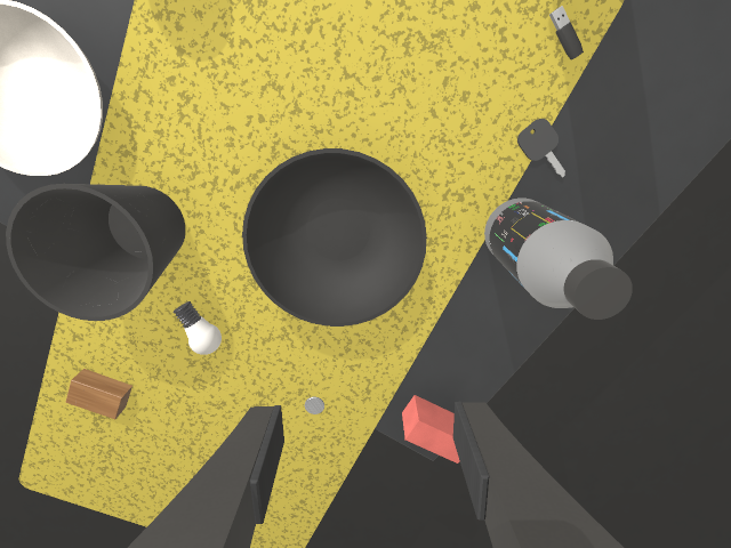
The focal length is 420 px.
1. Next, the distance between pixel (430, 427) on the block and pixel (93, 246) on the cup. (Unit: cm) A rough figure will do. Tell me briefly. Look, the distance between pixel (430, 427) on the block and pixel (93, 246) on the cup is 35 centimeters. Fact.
Straight line: 35 centimeters.
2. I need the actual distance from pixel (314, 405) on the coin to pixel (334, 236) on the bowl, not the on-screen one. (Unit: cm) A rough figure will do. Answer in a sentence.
It comes to 19 centimeters.
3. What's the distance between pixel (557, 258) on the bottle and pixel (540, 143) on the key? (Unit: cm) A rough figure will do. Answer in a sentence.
It comes to 14 centimeters.
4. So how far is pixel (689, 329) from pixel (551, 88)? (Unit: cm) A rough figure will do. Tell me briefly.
Straight line: 140 centimeters.
